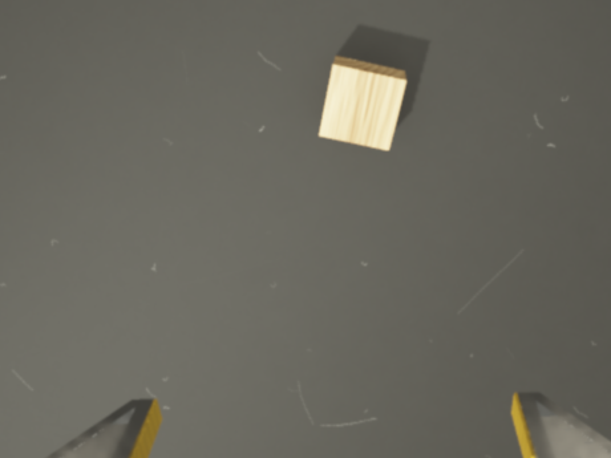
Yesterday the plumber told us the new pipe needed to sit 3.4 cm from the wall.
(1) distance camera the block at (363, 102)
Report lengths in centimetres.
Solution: 28.5
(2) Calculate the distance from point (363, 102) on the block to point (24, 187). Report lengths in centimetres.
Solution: 20
